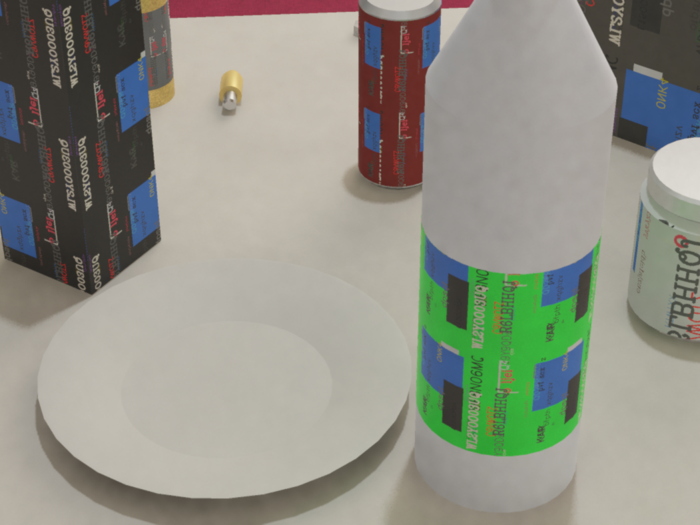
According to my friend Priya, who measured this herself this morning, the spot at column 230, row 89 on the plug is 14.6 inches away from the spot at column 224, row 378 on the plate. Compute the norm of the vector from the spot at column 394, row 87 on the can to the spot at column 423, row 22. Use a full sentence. Between the spot at column 394, row 87 on the can and the spot at column 423, row 22, the distance is 2.3 inches.
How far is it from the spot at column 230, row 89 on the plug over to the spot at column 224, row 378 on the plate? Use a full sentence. In the real scene, the spot at column 230, row 89 on the plug and the spot at column 224, row 378 on the plate are separated by 14.6 inches, point to point.
